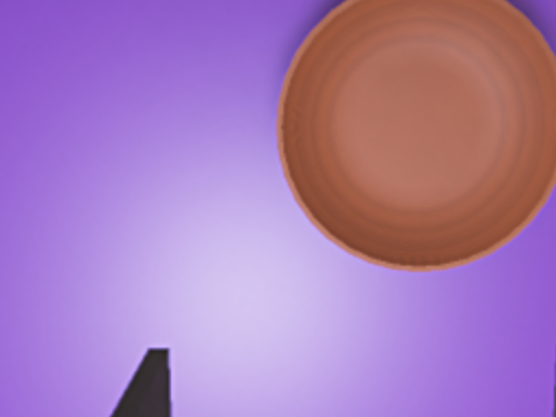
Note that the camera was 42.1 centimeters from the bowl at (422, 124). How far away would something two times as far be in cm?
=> 84.2 centimeters
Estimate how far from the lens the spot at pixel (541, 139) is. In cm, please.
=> 40.8 centimeters
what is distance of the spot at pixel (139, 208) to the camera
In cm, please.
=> 43.5 centimeters
